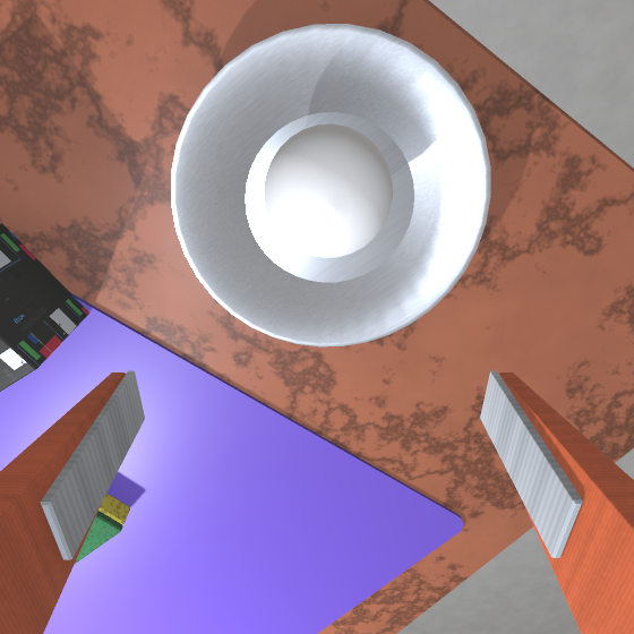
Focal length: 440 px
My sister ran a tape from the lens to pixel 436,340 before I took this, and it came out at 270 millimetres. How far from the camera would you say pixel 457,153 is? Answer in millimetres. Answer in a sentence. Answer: That's 205 millimetres.
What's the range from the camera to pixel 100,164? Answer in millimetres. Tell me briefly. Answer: 218 millimetres from the camera.
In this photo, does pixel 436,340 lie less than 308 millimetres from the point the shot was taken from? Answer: Yes.
